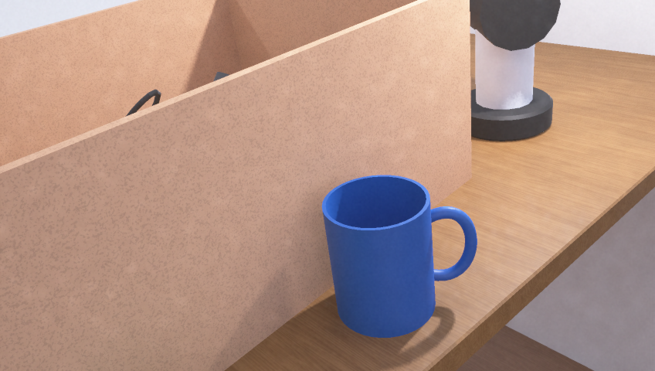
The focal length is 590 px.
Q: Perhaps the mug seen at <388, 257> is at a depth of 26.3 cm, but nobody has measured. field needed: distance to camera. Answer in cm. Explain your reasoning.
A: True size ≈ 12.0 cm
Edges: (330, 264), (477, 241)
Size in pixels = sqrt((477 - 330)^2 + (264 - 241)^2) = 149 px
Distance = focal length * true size / size in pixels = 590 * 12.0 / 149 = 47.5 cm
